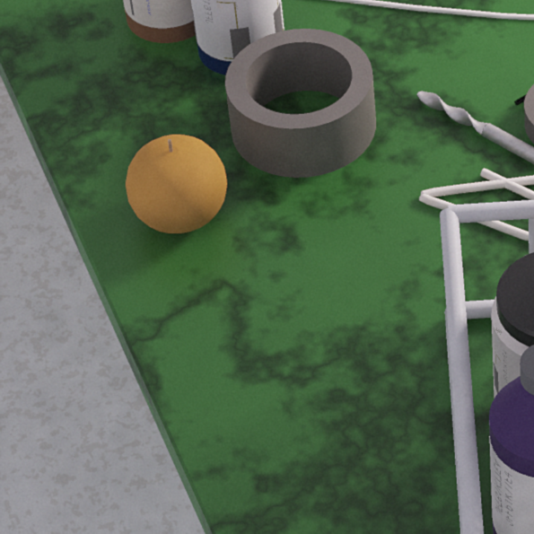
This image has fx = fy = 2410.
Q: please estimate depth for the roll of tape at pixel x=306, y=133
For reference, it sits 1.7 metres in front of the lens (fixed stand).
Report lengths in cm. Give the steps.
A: Distance ~ 170.0 cm, as given
So the depth is 170.0 cm.
